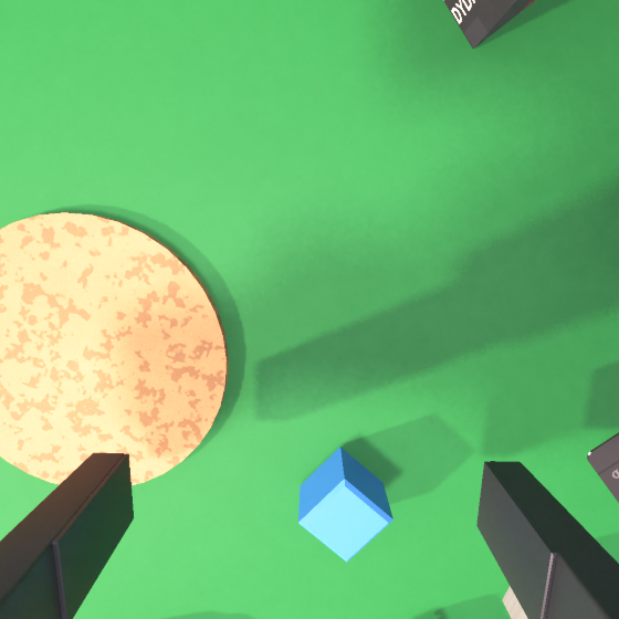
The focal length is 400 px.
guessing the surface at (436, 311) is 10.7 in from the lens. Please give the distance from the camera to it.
Roughly 5.4 in

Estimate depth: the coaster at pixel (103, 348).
Roughly 5.4 in

